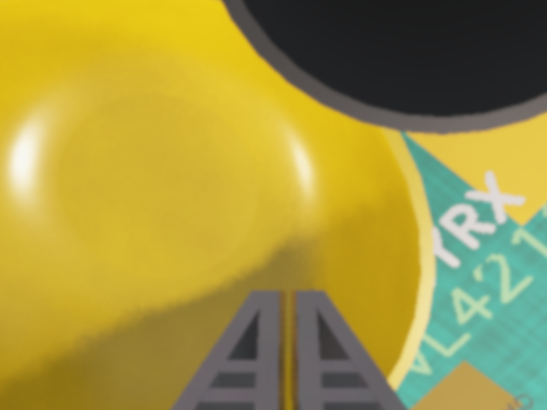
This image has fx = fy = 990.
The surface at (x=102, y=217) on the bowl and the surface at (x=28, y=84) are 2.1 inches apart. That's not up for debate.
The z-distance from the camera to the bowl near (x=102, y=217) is 13.2 inches.
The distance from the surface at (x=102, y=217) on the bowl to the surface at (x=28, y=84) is 2.1 inches.
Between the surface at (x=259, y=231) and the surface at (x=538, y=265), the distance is 3.8 inches.
